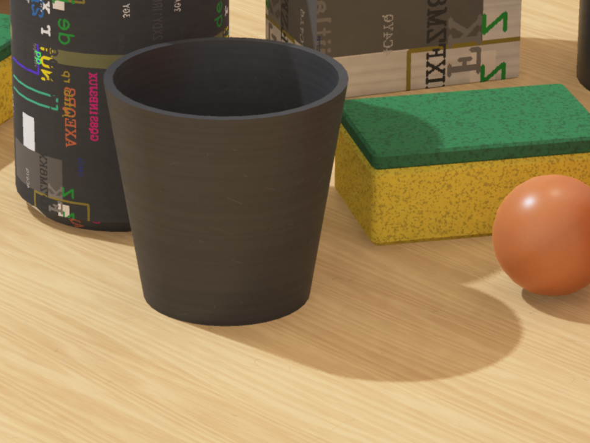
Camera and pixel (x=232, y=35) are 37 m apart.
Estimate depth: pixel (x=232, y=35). 37 m can't be right. It looks like about 1.235 m.
